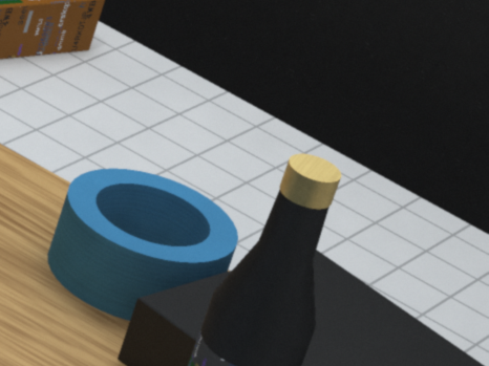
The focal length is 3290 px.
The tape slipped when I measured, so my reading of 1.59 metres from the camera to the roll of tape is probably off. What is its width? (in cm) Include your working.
Distance from the camera ≈ 207.8 cm
Opposite edges: (59, 220), (219, 273)
Size in pixels = √((219 − 59)² + (273 − 220)²) = 169 px
Real size = distance from the camera × size in pixels ÷ focal length = 207.8 × 169 ÷ 3290 = 10.7 cm
